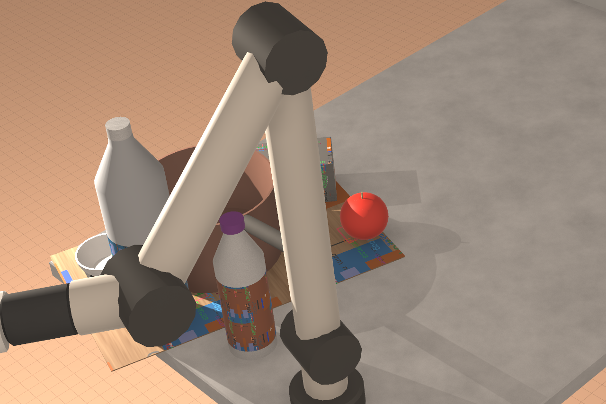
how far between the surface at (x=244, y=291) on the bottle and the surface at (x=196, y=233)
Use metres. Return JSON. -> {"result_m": 0.38}
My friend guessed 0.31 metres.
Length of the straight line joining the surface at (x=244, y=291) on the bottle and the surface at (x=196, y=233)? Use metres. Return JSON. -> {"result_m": 0.38}
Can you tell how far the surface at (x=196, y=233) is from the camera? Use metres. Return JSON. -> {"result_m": 1.27}
